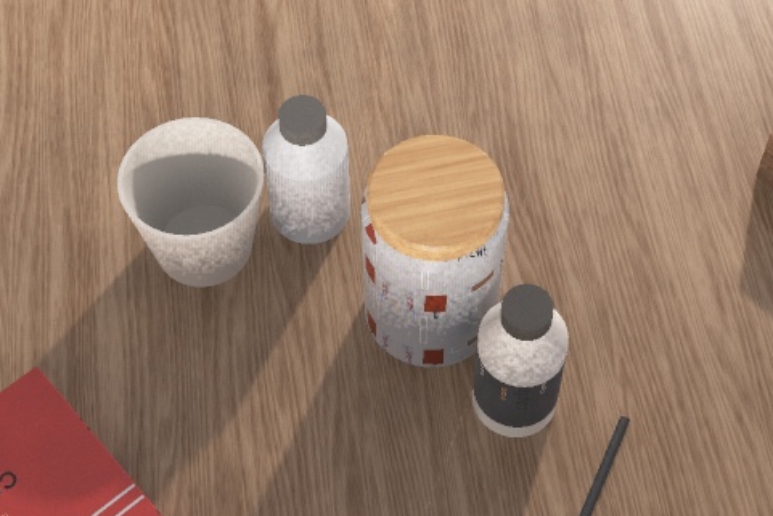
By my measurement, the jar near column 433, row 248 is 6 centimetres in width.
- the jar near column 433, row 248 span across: 6 centimetres
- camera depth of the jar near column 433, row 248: 65 centimetres
